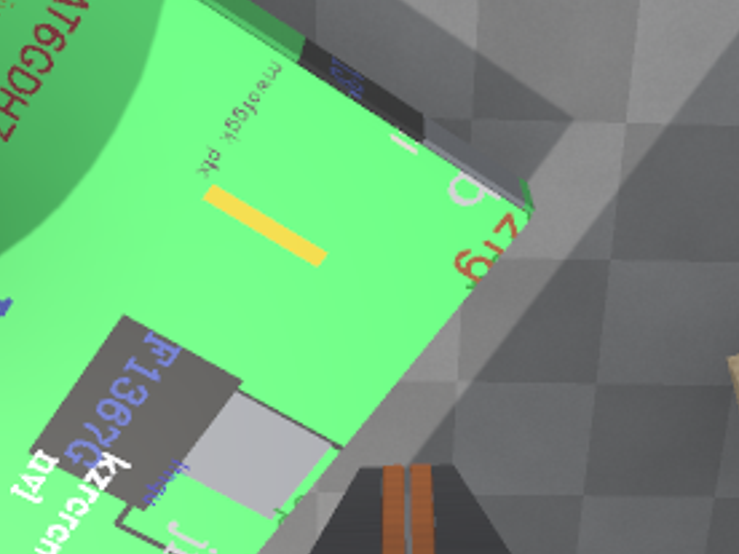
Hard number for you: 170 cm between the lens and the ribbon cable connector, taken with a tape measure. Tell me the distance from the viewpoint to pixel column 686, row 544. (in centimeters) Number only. 23
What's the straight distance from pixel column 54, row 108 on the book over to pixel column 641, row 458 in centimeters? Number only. 13
